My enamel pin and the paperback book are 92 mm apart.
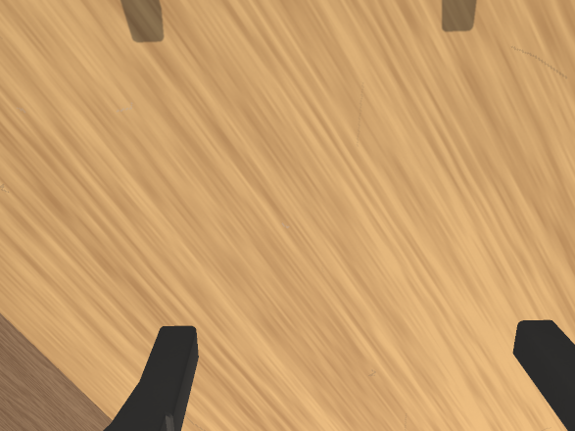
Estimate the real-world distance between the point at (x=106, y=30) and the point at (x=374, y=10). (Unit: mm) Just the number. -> 87
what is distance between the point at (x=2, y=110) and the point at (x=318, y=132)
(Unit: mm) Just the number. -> 108
